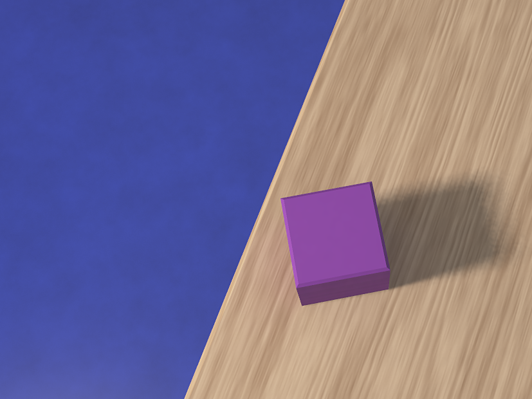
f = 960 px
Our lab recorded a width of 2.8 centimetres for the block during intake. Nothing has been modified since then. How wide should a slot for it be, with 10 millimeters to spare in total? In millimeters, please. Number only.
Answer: 38
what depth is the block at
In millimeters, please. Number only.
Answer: 288
